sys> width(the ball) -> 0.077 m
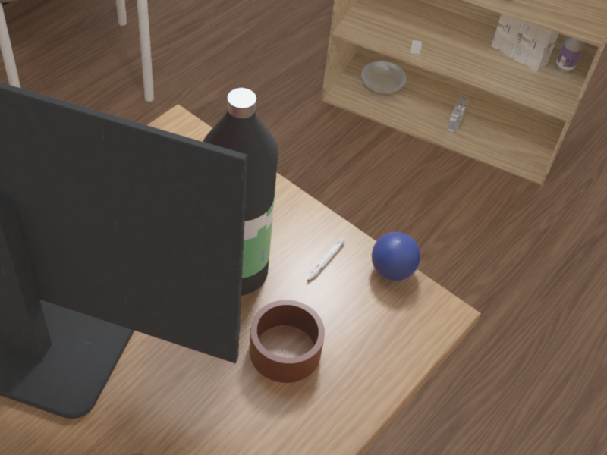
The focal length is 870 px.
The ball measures 0.077 m across.
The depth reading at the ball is 1.383 m.
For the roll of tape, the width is 0.109 m.
